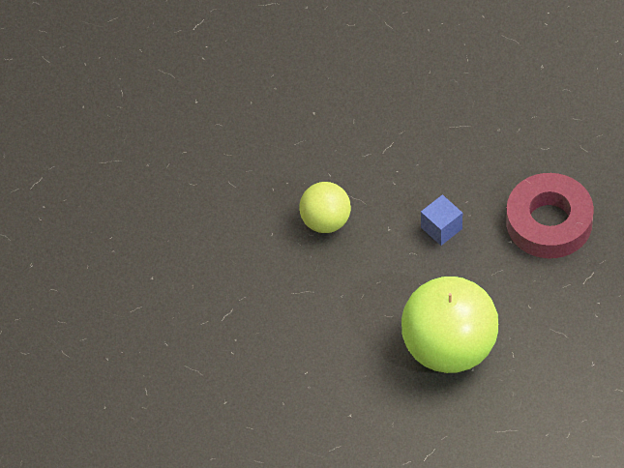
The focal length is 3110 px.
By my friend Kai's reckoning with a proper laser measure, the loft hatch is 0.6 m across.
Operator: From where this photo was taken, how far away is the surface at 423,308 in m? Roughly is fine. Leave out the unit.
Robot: 2.3
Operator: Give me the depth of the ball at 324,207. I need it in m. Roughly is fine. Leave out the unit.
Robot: 2.4
